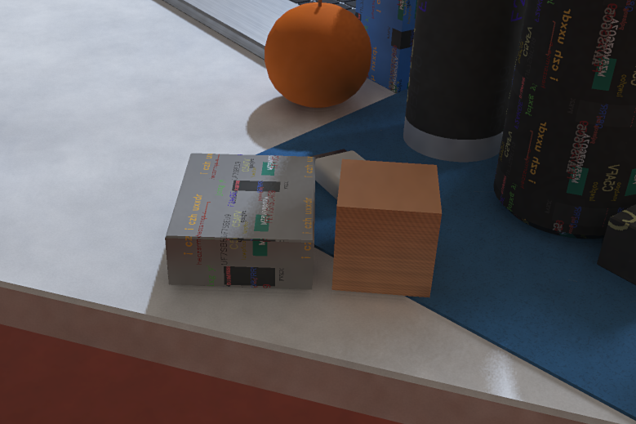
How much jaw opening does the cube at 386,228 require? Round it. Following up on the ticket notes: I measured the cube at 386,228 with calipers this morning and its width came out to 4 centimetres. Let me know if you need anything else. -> 4 centimetres wide.
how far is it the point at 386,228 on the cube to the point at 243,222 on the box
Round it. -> I get 6 centimetres.
